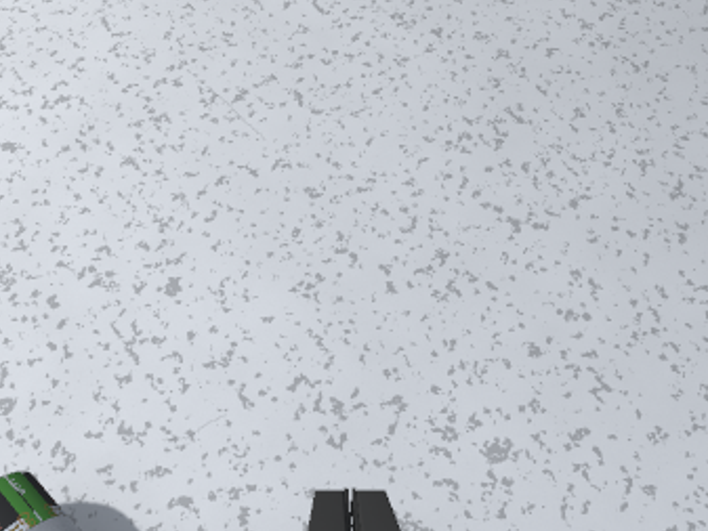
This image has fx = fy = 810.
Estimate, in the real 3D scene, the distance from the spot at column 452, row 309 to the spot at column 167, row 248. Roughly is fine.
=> 4 inches
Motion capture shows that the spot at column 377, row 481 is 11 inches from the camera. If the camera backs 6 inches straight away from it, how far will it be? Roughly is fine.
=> 17 inches
